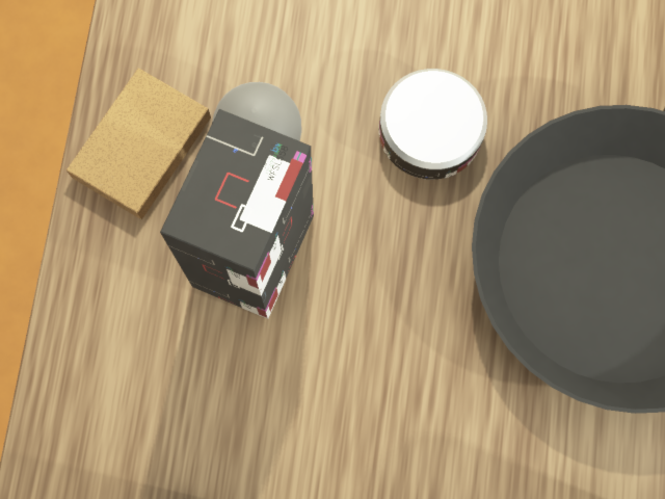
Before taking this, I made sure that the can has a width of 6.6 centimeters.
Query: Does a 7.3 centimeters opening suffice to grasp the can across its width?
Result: yes
